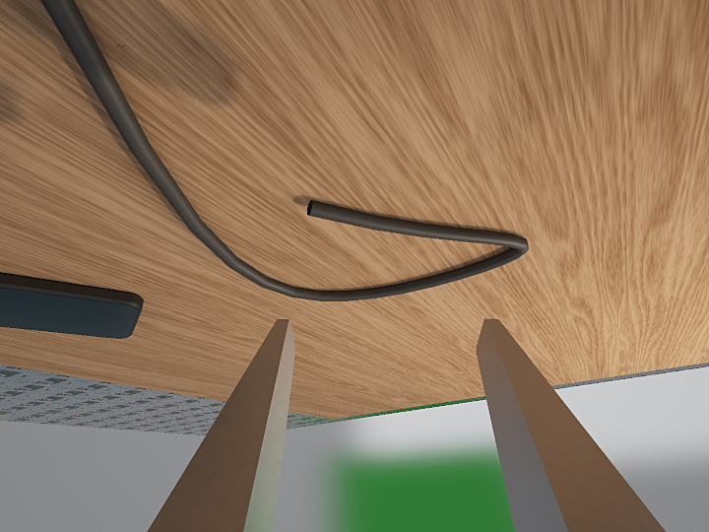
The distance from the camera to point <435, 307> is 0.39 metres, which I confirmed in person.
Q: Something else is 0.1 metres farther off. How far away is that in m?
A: That would be 0.49 metres.
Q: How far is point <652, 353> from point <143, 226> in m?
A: I get 0.677 metres.
